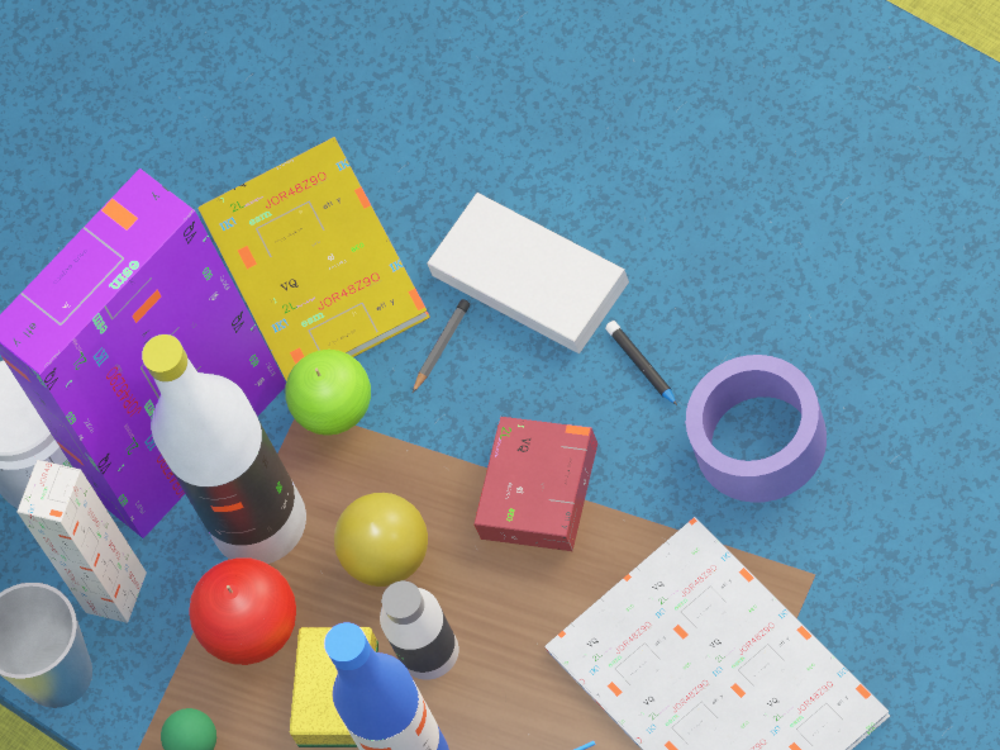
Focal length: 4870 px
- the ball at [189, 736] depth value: 3.68 meters.
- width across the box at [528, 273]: 0.08 meters.
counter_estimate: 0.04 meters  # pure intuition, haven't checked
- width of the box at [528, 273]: 0.08 meters.
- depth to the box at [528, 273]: 3.8 meters.
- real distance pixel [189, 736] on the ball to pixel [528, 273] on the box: 0.46 meters.
